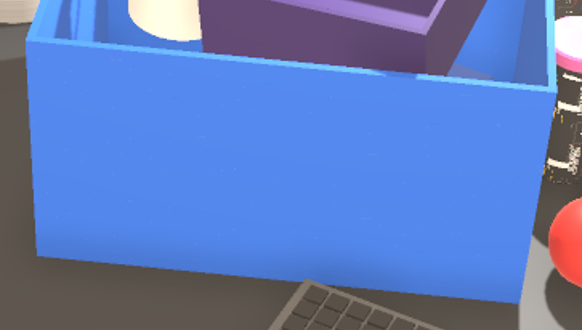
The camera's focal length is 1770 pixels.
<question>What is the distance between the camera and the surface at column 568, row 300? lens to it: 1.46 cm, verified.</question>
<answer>That 1.46 cm doesn't fit this picture. I'd estimate 1.46 m.</answer>
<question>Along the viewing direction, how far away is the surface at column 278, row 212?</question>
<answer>Close to 1.42 m.</answer>
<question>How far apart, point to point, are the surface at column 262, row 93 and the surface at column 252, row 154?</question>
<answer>0.06 m or so.</answer>
